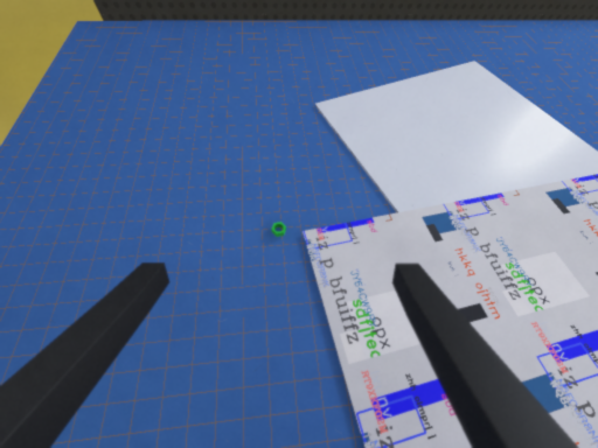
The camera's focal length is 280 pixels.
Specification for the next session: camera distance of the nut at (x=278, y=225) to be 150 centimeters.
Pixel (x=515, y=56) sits 35.8 centimeters from the camera.
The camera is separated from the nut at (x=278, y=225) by 21 centimeters.
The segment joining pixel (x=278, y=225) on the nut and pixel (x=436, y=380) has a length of 14 centimeters.
